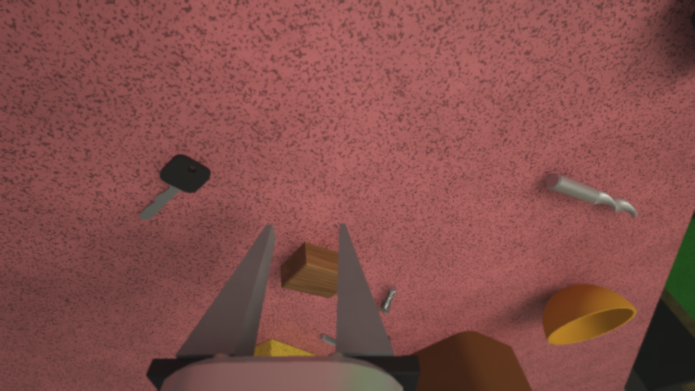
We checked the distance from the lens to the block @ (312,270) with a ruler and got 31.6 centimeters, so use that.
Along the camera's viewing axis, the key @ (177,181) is 24.7 centimeters out.
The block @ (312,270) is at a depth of 31.6 centimeters.
